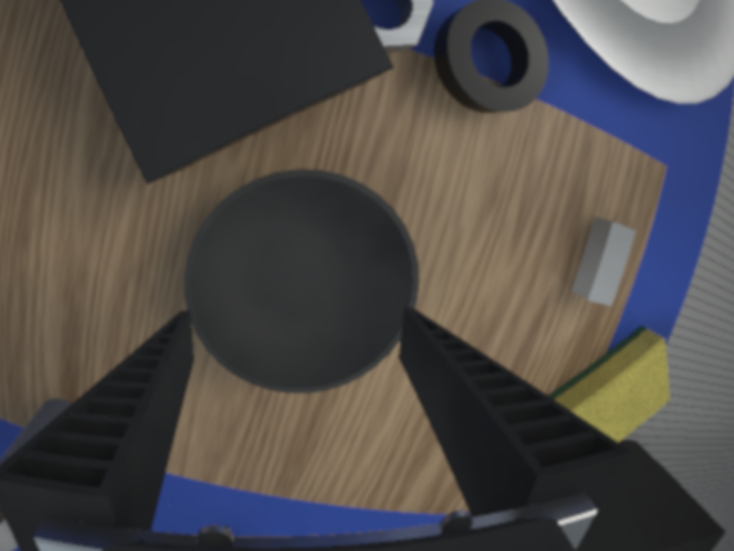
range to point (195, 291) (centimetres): 19.1
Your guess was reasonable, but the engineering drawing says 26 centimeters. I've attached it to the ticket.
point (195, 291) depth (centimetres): 26
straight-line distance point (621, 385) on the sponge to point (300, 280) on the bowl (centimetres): 28.4
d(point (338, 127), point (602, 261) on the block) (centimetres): 21.9
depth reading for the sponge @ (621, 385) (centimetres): 35.3
